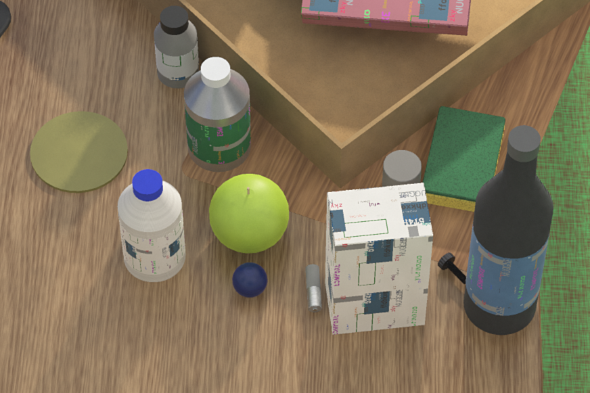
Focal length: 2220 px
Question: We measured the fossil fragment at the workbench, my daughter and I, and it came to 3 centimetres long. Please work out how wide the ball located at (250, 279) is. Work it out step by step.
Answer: Depth: about 227.4 cm
Edges: (232, 280), (266, 280)
Size in the image = 266 - 232 = 34 px
Actual size = depth * size in the image / focal length = 227.4 * 34 / 2220 = 3.5 cm
